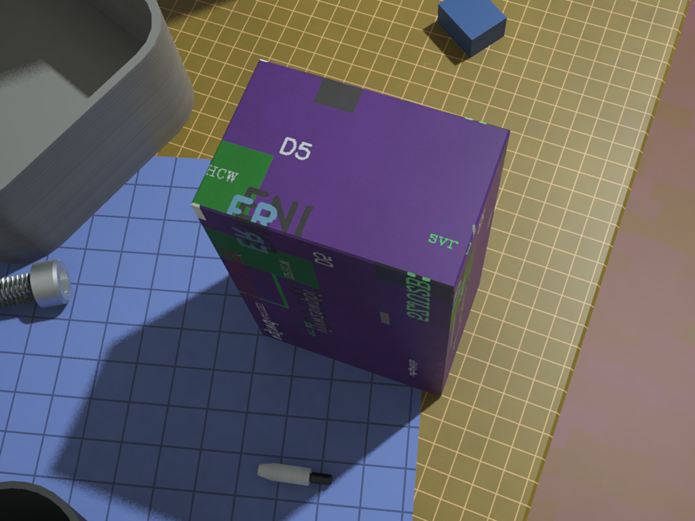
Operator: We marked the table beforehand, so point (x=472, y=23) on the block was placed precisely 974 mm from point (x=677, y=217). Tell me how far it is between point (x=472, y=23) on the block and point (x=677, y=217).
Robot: It's 974 mm.
